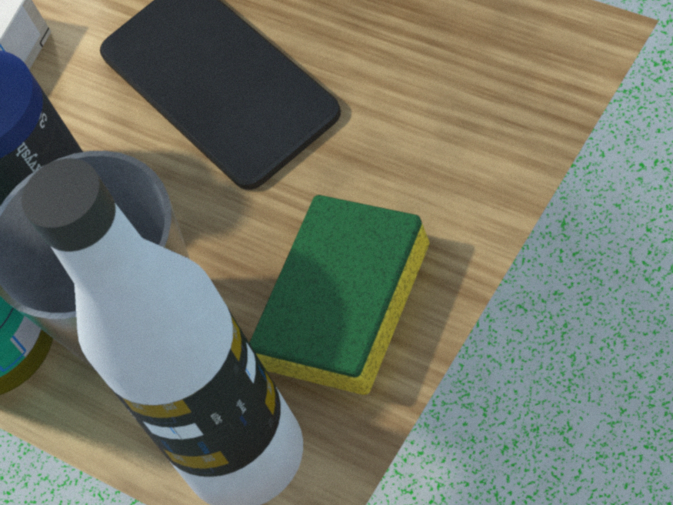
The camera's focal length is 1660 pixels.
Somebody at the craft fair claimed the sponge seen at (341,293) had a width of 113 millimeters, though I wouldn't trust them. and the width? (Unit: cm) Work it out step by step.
Distance: about 81.4 cm
Opposite edges: (282, 268), (400, 316)
Apparent size = sqrt((400 - 282)^2 + (316 - 268)^2) = 127 px
Actual size = distance * apparent size / focal length = 81.4 * 127 / 1660 = 6.2 cm
